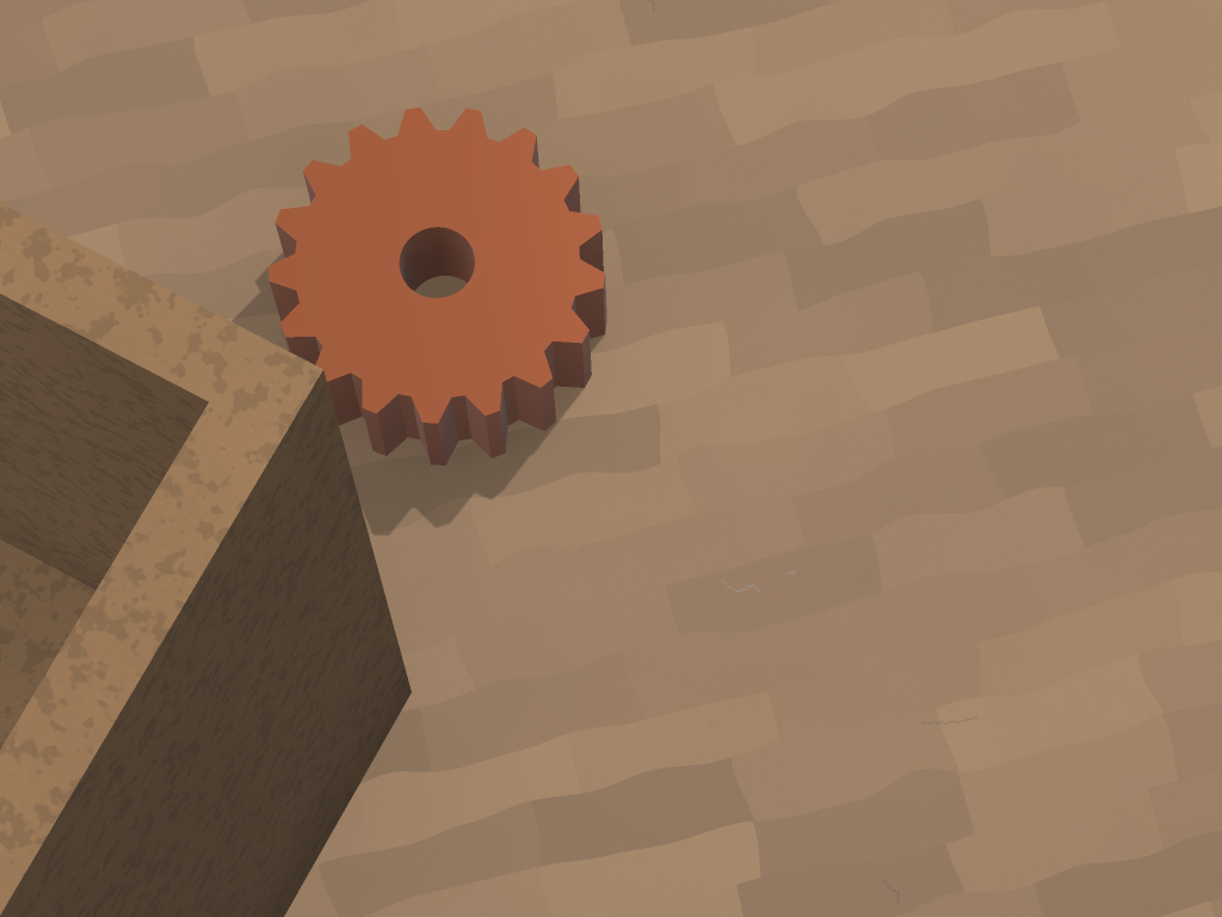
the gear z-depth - 60.4 centimetres
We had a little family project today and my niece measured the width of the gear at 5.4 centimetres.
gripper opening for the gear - 5.4 centimetres
